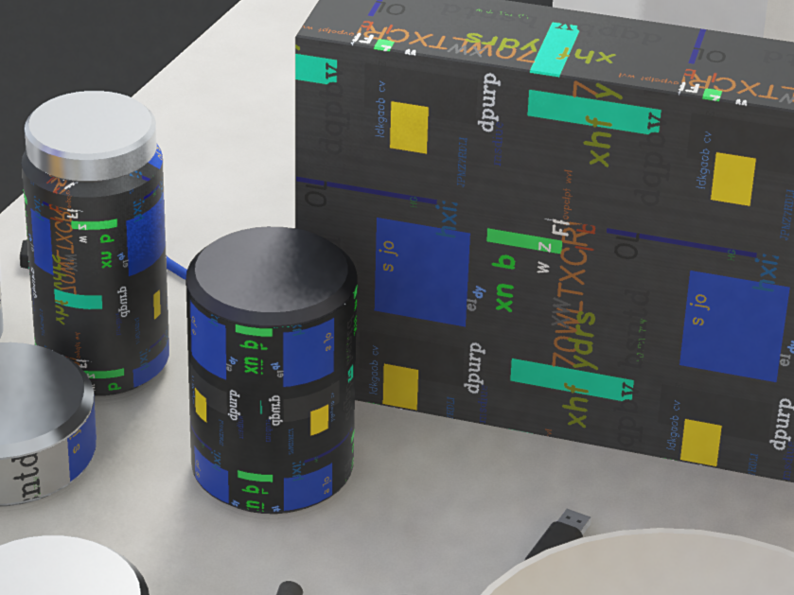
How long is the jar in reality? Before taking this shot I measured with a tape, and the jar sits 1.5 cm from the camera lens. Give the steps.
1.5 cm can't be right, so I'll go by the picture.
Depth ≈ 112.3 cm
Edges: (90, 91), (100, 394)
Size in pixels = √((100 - 90)² + (394 - 91)²) = 303 px
Focal length ≈ 2420 px
True size = depth × size in pixels / focal length = 112.3 × 303 / 2420 = 14.1 cm
